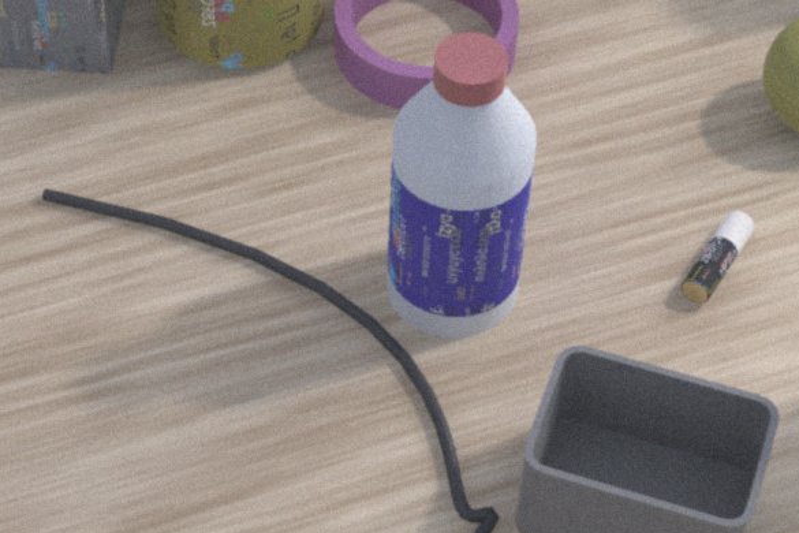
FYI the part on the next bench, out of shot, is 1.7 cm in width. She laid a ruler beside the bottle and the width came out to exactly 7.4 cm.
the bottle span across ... 7.4 cm
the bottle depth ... 105.4 cm
